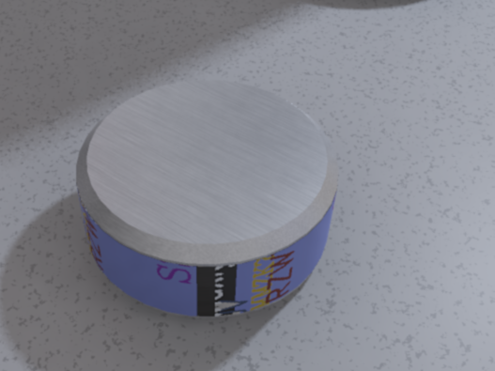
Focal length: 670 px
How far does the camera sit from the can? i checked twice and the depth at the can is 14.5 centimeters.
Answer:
14.5 centimeters
